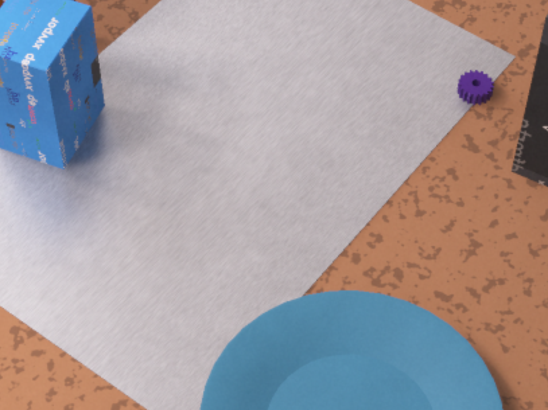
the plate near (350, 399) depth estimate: 40.5 inches.
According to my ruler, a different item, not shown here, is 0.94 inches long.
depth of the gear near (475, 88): 47.2 inches.
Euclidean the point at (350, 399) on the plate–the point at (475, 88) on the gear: 12.5 inches.
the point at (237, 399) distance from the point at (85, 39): 12.2 inches.
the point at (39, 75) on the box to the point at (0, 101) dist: 2.5 inches.
